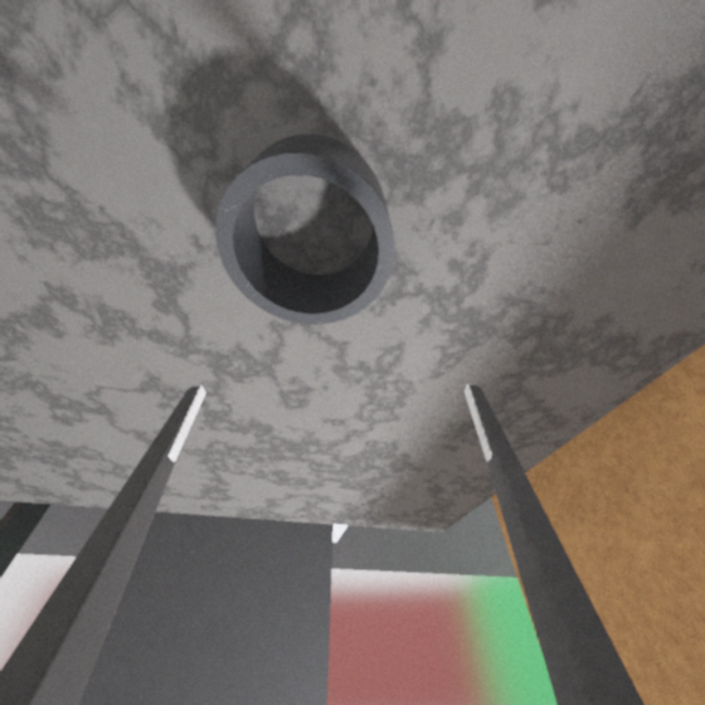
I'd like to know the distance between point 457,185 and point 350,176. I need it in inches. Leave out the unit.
3.2
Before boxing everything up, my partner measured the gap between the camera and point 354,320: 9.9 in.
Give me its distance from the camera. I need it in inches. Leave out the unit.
9.9
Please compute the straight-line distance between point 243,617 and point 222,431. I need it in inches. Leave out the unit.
48.4
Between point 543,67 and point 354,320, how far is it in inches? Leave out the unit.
7
